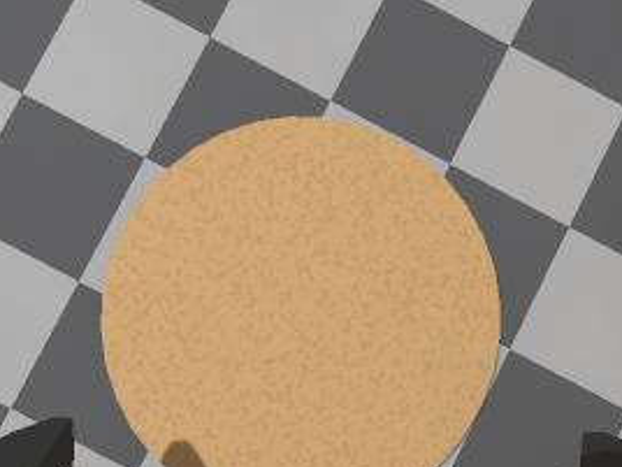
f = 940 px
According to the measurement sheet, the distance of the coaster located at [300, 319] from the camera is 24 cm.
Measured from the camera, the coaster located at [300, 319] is 24 cm away.
